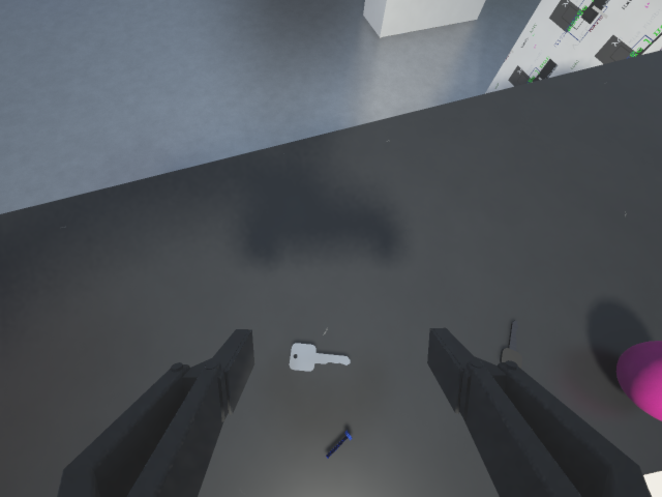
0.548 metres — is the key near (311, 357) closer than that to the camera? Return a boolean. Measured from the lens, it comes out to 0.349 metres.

True

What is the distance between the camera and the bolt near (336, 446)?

~0.31 metres

